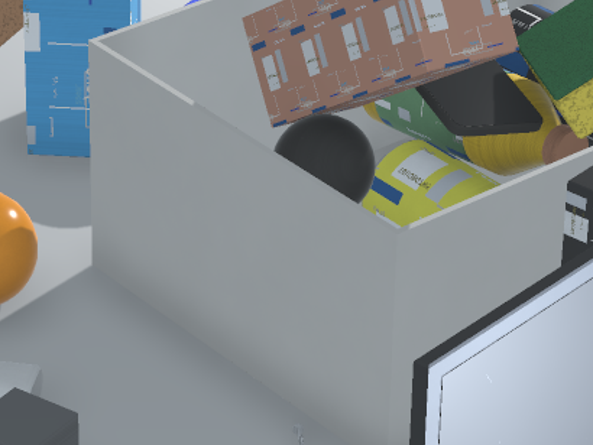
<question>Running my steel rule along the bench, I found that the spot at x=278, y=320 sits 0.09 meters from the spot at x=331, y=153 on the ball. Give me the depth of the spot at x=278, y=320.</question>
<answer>Roughly 1.59 meters.</answer>
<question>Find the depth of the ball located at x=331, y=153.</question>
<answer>Roughly 1.61 meters.</answer>
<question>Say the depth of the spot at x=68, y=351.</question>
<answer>Roughly 1.64 meters.</answer>
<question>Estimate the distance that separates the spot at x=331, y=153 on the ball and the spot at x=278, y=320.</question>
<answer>0.09 meters.</answer>
